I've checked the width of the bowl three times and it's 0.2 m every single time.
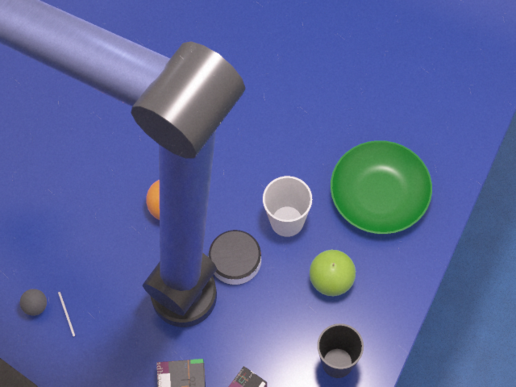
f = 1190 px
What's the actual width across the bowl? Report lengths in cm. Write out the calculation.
Actual size = 20.0 cm (given)
Answer: 20.0 cm
